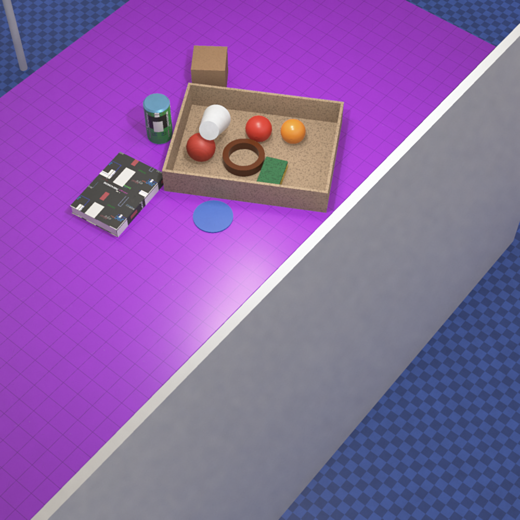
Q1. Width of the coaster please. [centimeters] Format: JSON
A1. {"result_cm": 10}

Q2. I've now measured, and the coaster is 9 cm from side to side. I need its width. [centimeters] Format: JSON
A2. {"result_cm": 9}

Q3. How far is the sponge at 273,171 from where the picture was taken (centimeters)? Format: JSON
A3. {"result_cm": 239}

